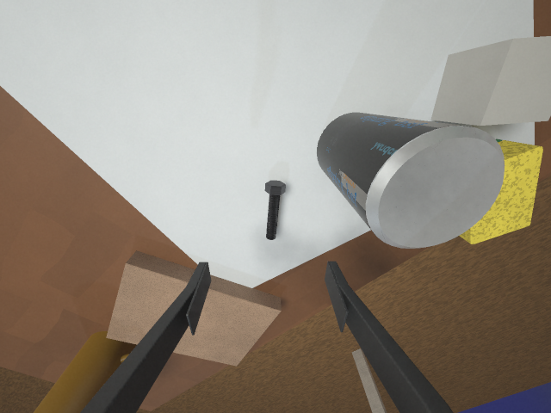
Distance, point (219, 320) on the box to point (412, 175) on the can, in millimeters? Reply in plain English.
Roughly 299 millimetres in a straight line.

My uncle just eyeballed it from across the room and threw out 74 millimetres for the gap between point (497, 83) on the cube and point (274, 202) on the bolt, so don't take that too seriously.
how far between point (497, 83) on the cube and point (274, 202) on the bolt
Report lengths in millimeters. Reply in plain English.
I'd say 189 millimetres.

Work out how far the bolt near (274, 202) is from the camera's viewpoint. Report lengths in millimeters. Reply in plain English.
Its depth is about 216 millimetres.

